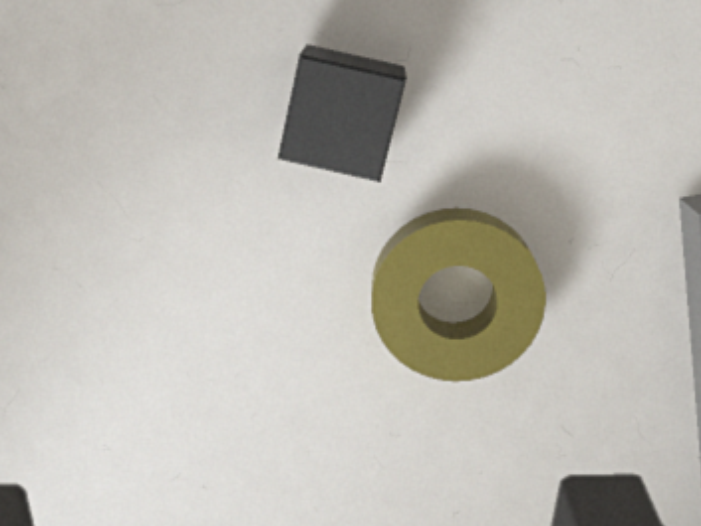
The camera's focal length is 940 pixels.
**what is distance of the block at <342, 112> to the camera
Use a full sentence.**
Along the camera's viewing axis, the block at <342, 112> is 13.4 inches out.

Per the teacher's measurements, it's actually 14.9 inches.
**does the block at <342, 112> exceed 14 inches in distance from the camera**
Yes.

